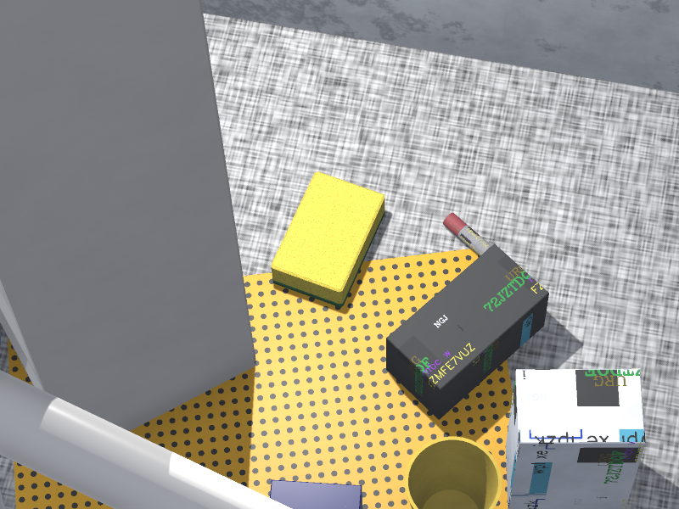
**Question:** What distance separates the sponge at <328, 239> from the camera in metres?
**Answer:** about 1.78 metres

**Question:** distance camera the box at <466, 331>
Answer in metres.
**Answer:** about 1.7 metres

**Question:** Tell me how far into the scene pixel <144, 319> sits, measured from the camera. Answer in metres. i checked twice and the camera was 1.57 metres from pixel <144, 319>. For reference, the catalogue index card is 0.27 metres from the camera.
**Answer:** 1.57 metres

